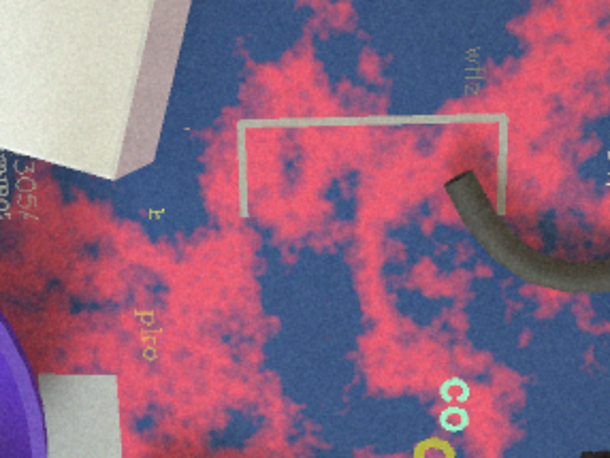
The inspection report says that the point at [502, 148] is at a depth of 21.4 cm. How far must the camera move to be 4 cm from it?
Going by the figure you gave, it's 17.4 cm.

